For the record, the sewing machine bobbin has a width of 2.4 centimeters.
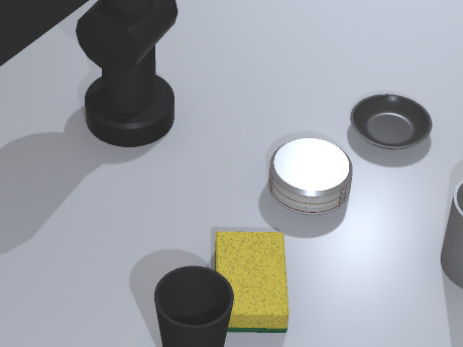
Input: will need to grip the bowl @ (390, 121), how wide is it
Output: 8.6 centimeters
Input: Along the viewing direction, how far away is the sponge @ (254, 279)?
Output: 119.3 centimeters
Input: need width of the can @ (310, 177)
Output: 8.3 centimeters
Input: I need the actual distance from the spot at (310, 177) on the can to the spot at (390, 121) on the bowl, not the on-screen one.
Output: 15.7 centimeters
